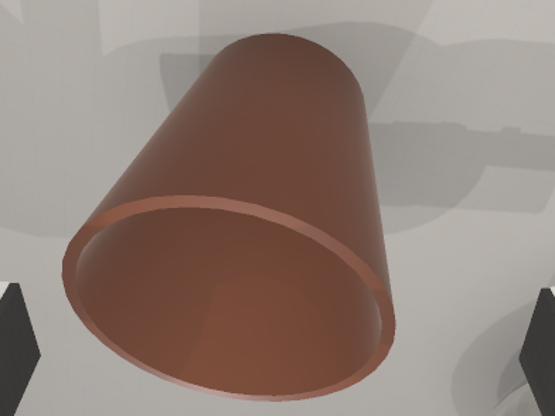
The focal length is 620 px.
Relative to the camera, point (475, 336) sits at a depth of 258 mm.
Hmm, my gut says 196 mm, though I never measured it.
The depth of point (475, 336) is 258 mm.
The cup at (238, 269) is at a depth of 184 mm.
